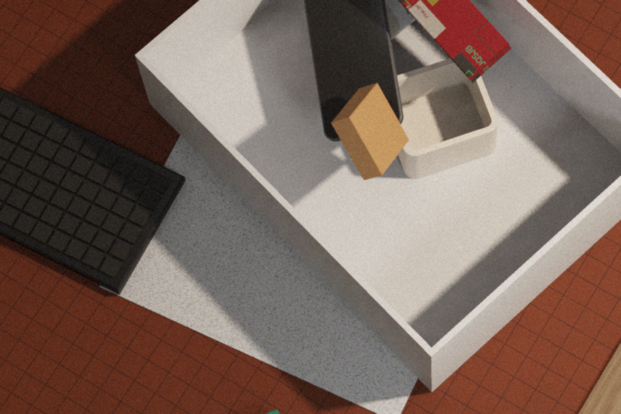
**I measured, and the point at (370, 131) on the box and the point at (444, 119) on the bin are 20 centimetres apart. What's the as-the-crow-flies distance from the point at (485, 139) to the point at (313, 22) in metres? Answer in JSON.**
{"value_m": 0.27}

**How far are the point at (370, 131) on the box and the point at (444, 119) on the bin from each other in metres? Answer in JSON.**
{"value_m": 0.2}

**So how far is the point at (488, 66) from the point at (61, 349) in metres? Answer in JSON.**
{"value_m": 0.67}

